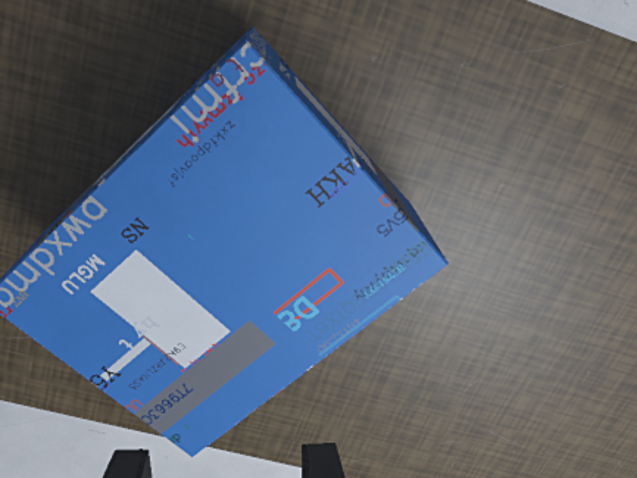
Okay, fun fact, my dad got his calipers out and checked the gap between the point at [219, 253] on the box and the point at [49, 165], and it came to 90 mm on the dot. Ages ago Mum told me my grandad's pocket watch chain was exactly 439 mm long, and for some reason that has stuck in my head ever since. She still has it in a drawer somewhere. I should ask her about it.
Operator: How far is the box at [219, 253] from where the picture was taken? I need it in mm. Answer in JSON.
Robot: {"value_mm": 173}
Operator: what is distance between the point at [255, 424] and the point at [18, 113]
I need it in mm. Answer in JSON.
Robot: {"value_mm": 175}
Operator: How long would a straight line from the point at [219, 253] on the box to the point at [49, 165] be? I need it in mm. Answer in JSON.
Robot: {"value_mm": 90}
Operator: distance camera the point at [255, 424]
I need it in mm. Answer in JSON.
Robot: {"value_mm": 273}
